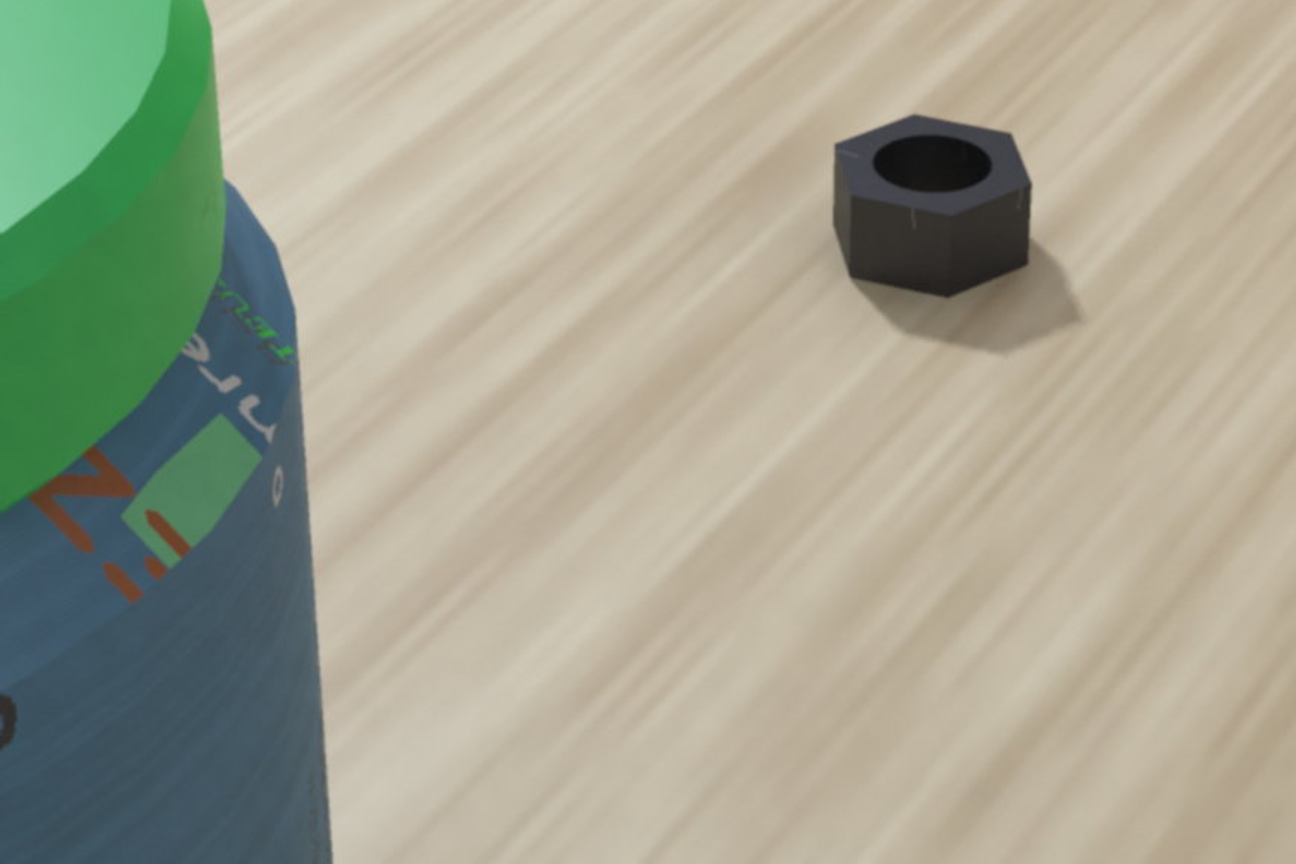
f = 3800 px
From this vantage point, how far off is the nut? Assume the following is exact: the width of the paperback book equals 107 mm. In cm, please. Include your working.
Actual size ~ 2.1 cm
Edge pixels: (832, 202), (1029, 209)
Size in the image = sqrt((1029 - 832)**2 + (209 - 202)**2) = 197 px
Distance from the camera = focal length * actual size / size in the image = 3800 * 2.1 / 197 = 40.5 cm
